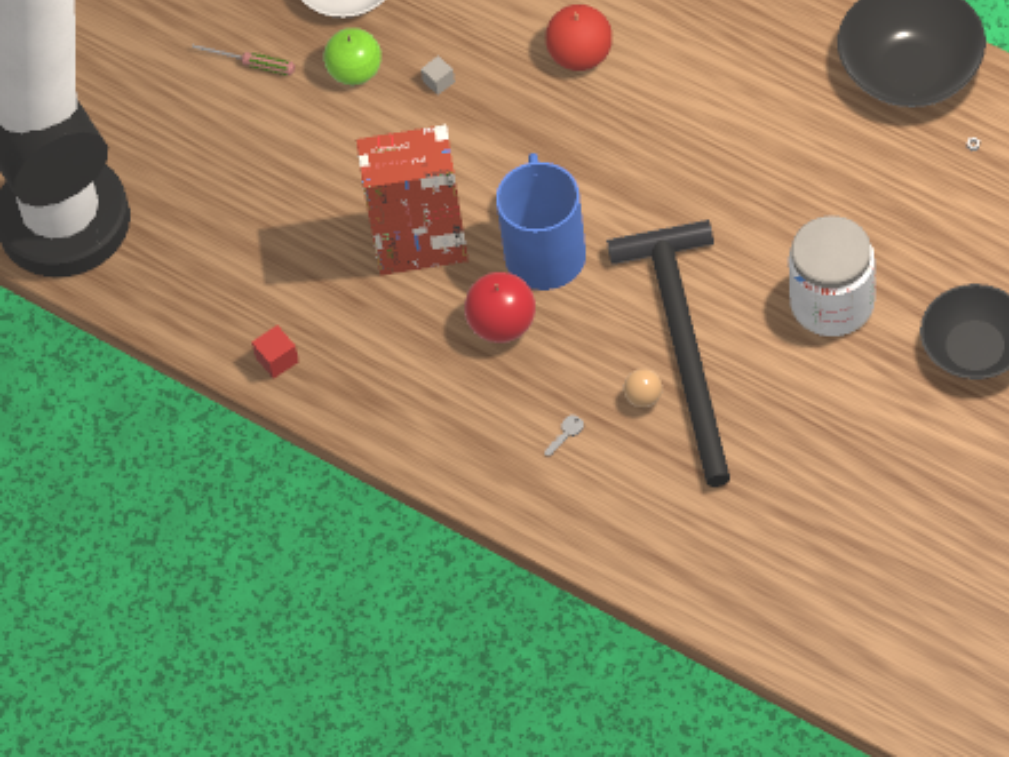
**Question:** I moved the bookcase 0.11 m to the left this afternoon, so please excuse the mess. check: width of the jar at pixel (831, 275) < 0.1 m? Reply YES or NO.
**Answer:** YES

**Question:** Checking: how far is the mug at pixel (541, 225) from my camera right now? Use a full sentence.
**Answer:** The camera sees the mug at pixel (541, 225) at a depth of 4.37 m.

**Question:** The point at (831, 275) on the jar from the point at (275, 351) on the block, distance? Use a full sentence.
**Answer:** A straight line from the point at (831, 275) on the jar to the point at (275, 351) on the block would be 0.58 m long.

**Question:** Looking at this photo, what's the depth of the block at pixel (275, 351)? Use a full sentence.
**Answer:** The range from the camera to the block at pixel (275, 351) is 4.26 m.

